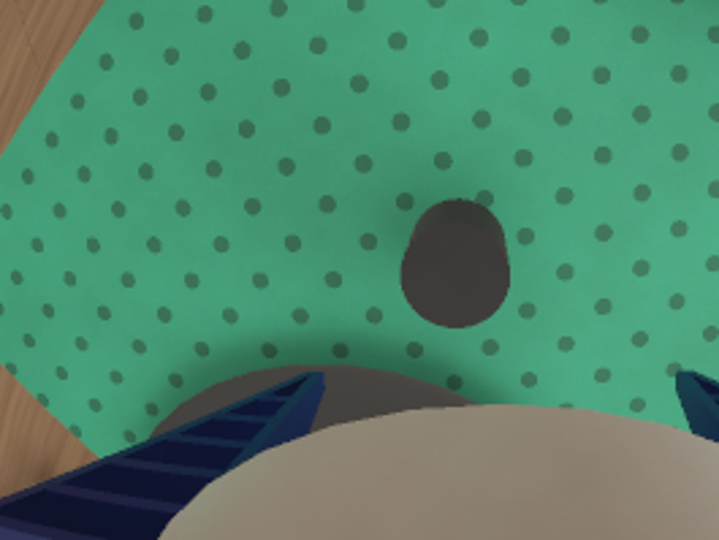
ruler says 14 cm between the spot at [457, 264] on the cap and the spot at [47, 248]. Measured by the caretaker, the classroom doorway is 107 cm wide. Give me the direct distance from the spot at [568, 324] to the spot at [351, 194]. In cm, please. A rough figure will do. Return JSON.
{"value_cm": 7}

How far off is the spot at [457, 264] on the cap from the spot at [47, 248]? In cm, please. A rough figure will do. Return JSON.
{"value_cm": 14}

